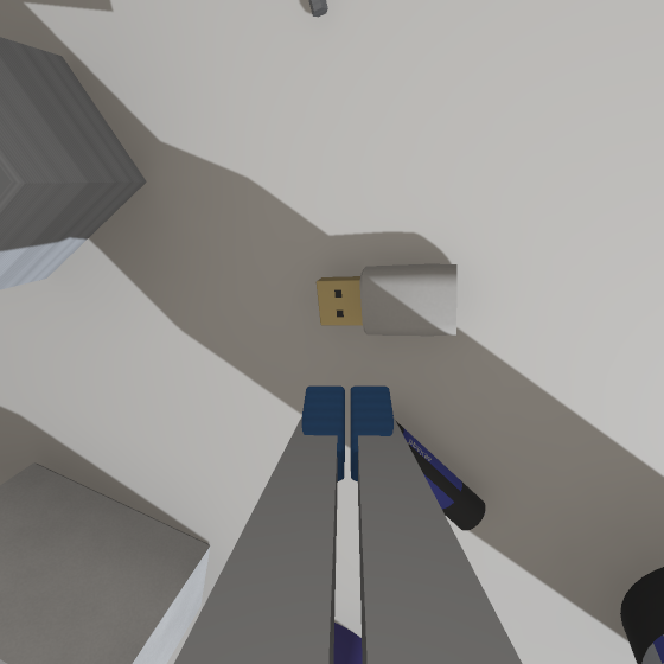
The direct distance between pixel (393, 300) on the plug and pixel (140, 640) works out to 5.4 inches.
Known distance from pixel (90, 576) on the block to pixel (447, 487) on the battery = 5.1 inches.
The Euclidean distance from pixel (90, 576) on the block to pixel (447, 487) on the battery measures 5.1 inches.
